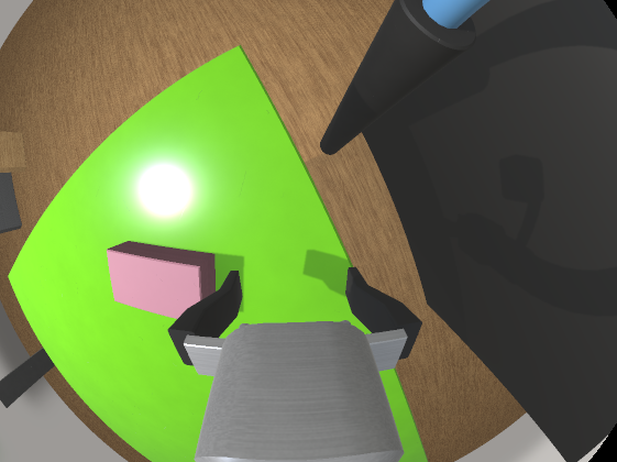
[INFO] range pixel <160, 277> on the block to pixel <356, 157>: 101 centimeters
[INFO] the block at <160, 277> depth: 16 centimeters
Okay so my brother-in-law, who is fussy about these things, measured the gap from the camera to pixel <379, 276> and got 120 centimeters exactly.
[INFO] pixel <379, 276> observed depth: 120 centimeters
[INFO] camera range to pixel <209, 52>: 93 centimeters
